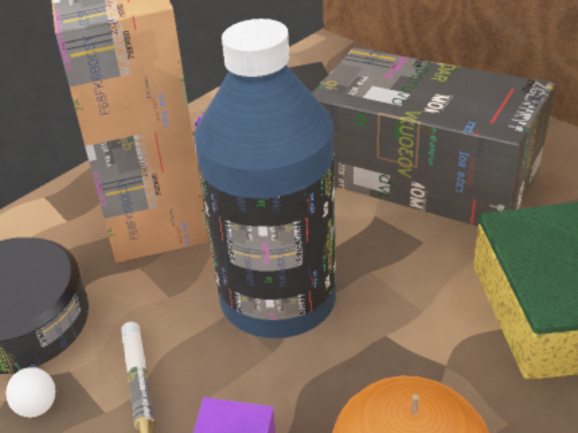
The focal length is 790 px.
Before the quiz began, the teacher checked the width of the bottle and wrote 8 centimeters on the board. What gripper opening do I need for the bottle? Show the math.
Physical size = 8.0 cm (your figure)
So the width is 8.0 cm.
